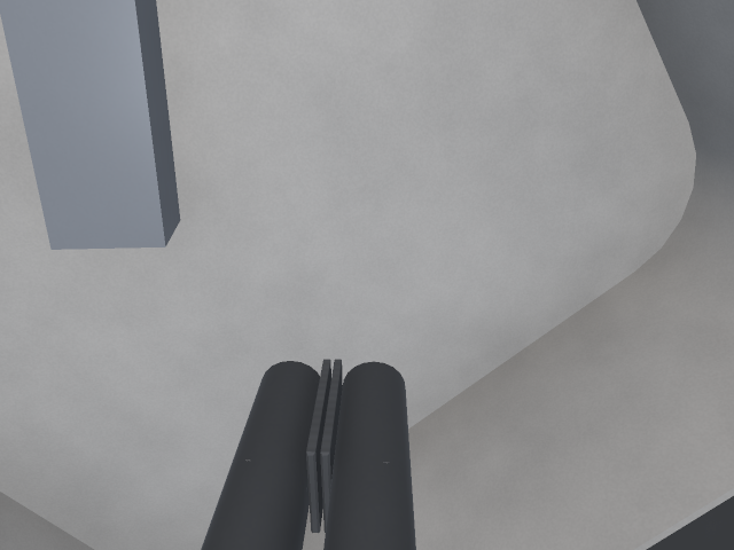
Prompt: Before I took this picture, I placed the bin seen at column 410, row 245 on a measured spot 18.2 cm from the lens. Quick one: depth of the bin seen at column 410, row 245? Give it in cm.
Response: The answer is 18.2 cm.

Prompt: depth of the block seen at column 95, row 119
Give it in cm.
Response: Depth: 13 cm.

